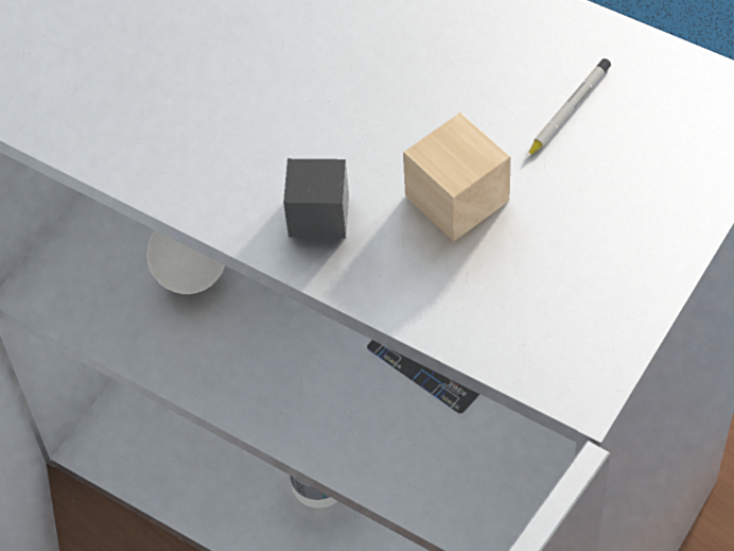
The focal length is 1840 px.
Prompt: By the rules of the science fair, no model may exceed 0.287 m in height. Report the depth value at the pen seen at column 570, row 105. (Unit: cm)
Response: About 108.7 cm from the camera.

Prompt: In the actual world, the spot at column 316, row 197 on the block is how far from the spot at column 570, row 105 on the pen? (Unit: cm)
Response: Straight line: 17 cm.

